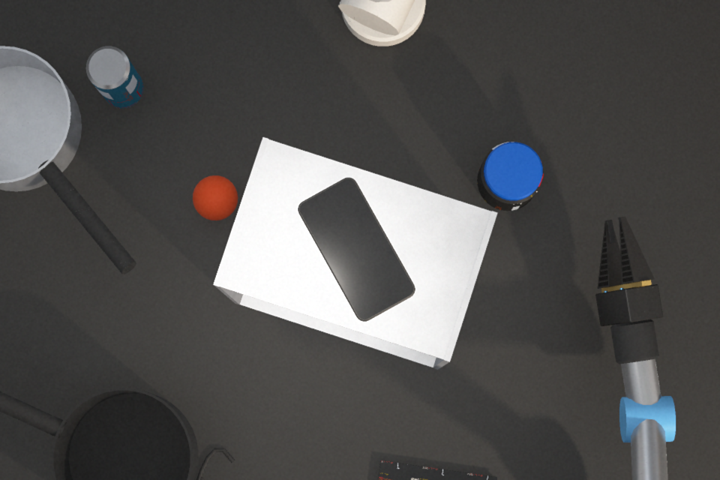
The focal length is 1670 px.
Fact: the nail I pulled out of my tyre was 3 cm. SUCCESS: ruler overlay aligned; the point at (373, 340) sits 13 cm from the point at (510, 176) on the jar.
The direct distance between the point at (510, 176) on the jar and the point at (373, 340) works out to 13 cm.
